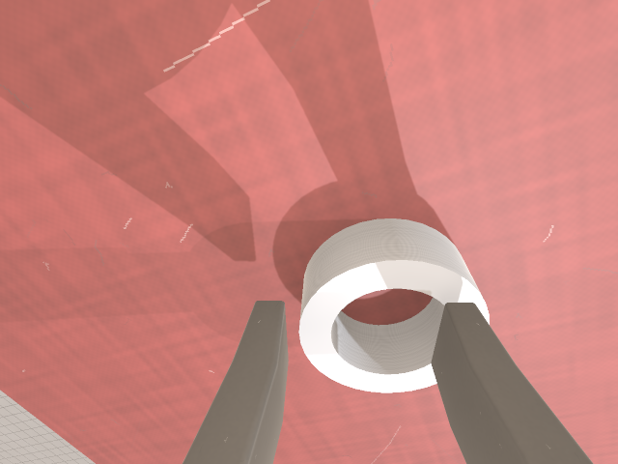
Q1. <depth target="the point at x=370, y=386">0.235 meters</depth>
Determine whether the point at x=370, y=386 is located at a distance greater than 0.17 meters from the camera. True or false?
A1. true

